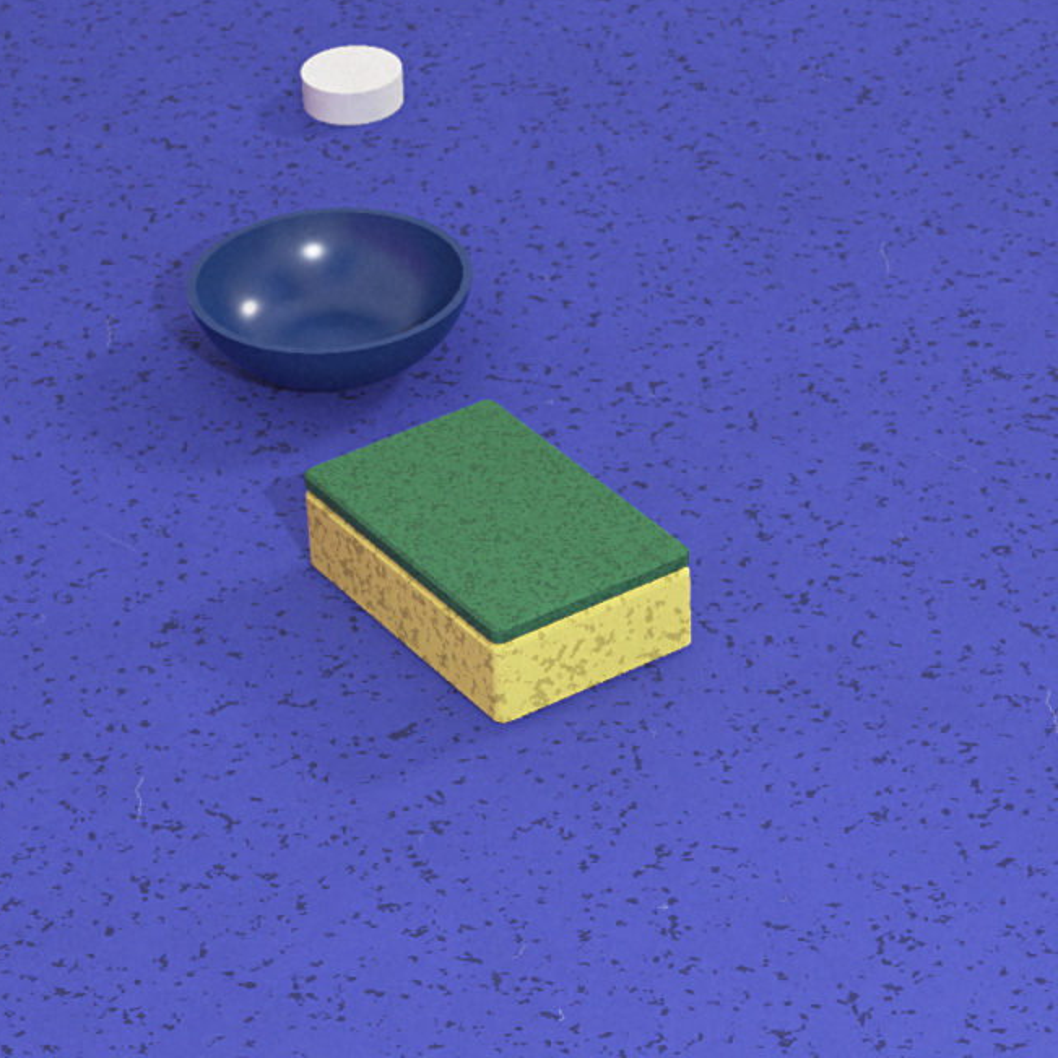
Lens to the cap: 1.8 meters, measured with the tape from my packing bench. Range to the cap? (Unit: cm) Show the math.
Depth ≈ 180.0 cm (from the question)
No estimate is needed, so the answer is 180.0 cm.
